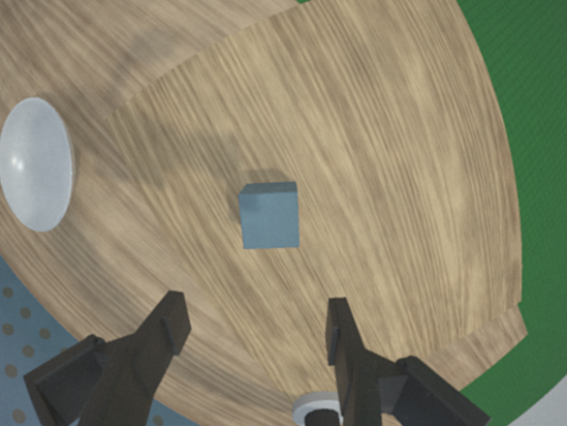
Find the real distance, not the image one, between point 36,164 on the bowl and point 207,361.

34.1 centimeters or so.

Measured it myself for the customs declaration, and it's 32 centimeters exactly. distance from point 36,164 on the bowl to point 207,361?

Based on your figure, 32 centimeters.

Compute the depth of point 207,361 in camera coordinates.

The camera is 30.4 centimeters from point 207,361.

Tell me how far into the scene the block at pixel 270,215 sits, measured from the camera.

That's 20 centimeters.

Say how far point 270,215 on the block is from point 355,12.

I get 19 centimeters.

